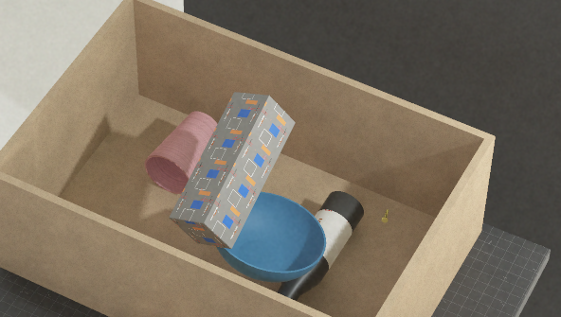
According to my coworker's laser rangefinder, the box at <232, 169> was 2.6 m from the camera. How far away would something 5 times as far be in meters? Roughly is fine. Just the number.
13

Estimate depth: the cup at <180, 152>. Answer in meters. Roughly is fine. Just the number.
2.8

